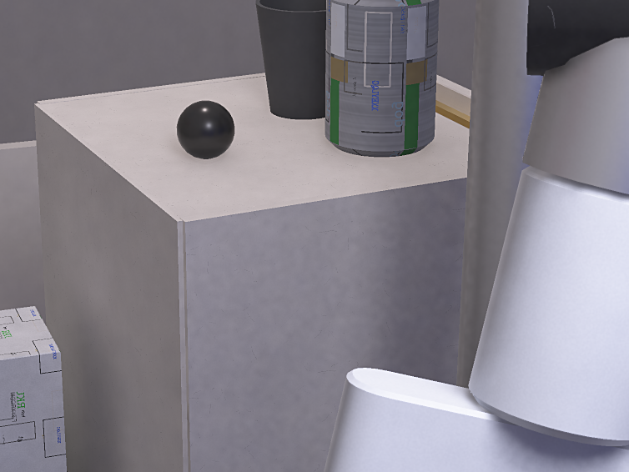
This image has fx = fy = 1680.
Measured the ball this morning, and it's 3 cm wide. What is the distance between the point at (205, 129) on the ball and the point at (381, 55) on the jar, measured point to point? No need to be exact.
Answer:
~10 cm
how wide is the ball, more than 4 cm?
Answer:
No
